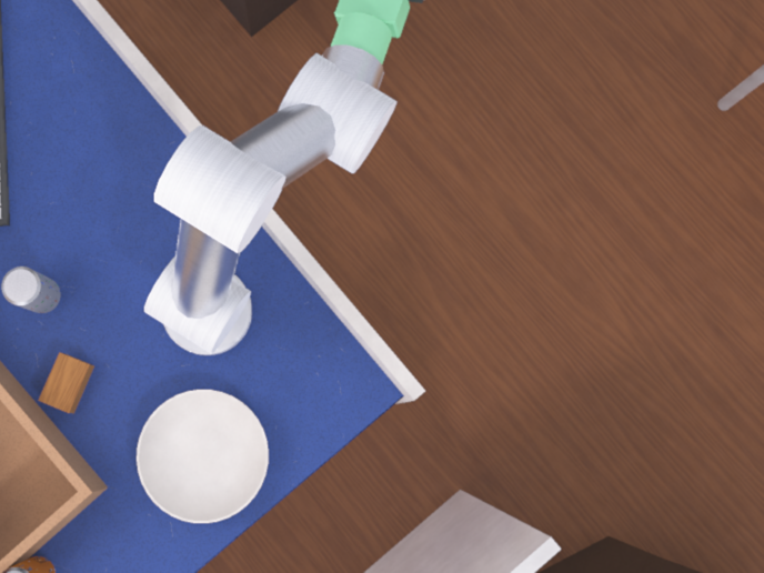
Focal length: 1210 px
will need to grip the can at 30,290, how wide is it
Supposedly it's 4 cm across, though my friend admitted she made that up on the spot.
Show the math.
Depth ≈ 164.6 cm
Endpoints: (22, 307), (39, 273)
Apparent size = √((39 − 22)² + (307 − 273)²) = 38 px
True size = depth × apparent size / focal length = 164.6 × 38 / 1210 = 5.2 cm
